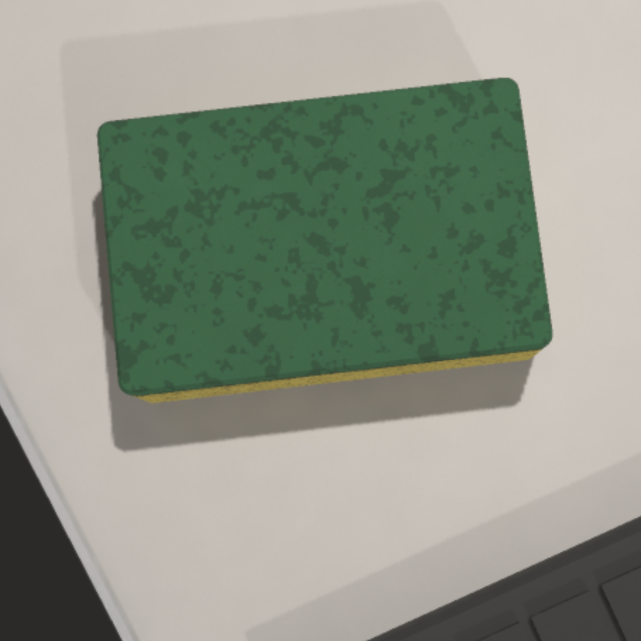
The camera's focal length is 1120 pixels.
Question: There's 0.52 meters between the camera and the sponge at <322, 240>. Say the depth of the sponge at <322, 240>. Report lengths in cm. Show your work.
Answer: Distance = 52.0 cm (your figure)
So the depth is 52.0 cm.
